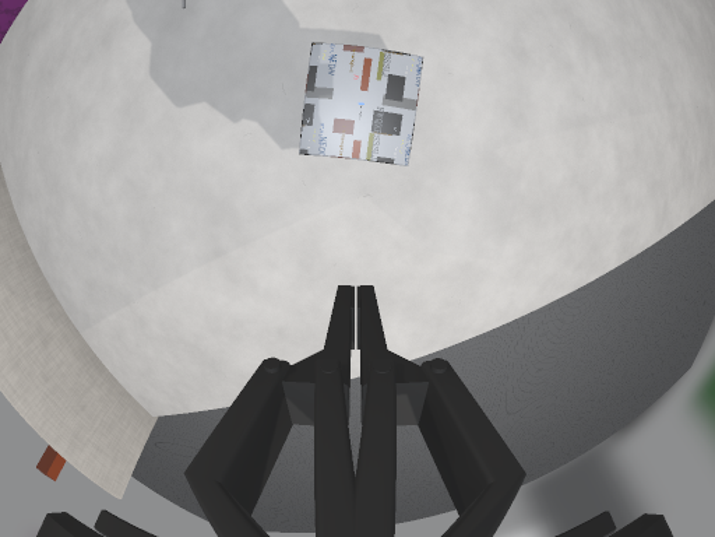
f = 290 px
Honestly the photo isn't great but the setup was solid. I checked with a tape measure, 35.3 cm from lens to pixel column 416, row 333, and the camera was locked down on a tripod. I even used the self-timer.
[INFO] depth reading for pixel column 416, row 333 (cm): 35.3
